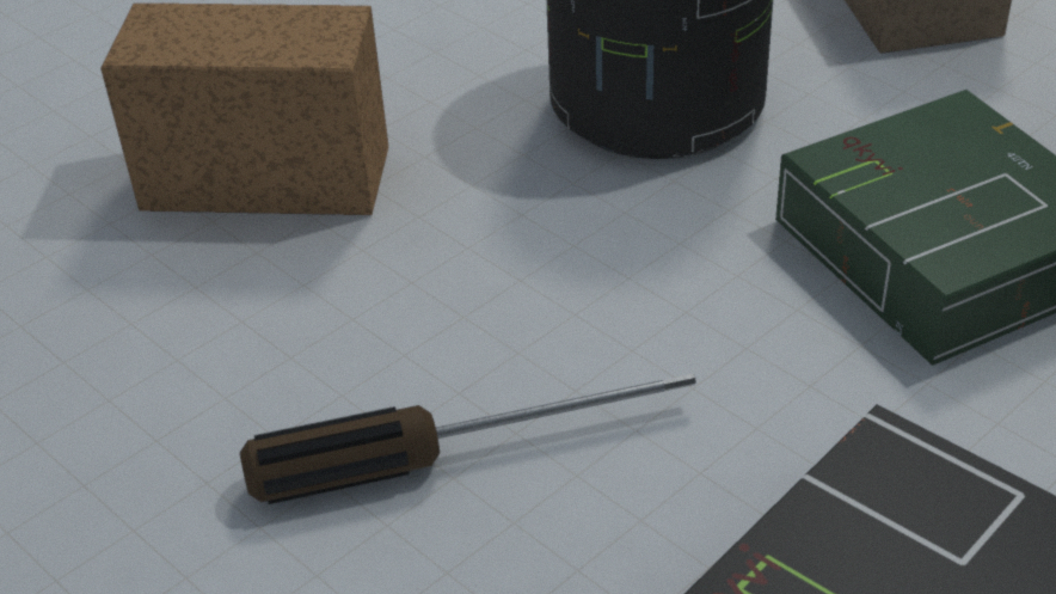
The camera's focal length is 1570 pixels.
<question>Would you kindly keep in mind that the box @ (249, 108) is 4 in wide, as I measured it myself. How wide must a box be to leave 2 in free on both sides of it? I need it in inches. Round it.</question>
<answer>8 in</answer>
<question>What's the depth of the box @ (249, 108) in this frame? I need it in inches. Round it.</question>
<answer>23 in</answer>
